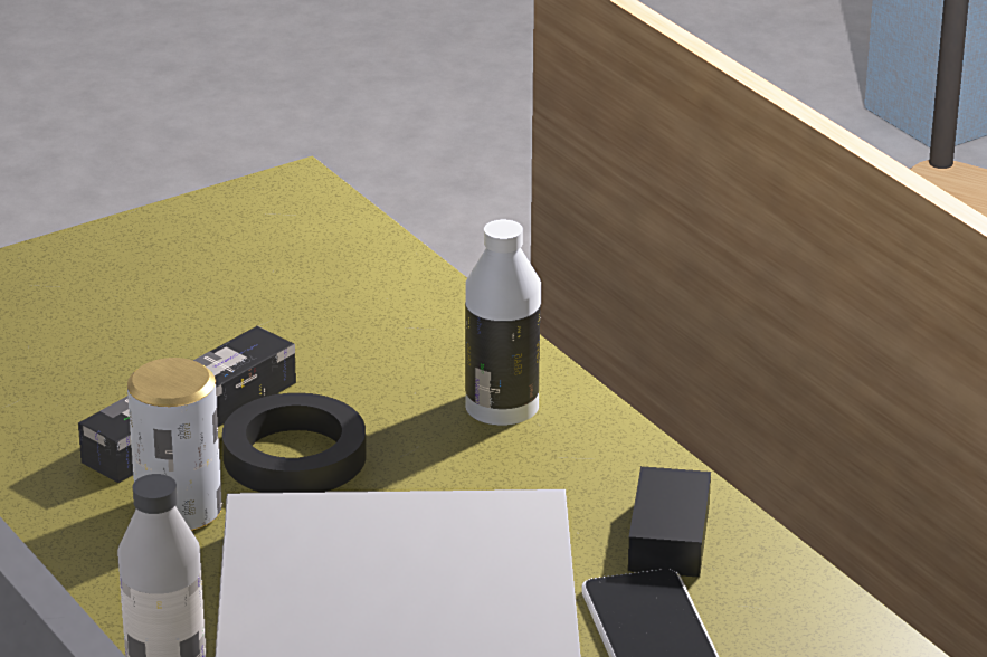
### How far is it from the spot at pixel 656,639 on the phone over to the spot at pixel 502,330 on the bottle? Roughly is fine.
approx. 33 centimetres

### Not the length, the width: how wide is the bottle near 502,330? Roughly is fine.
approx. 6 centimetres

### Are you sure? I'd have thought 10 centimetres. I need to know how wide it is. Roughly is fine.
approx. 6 centimetres

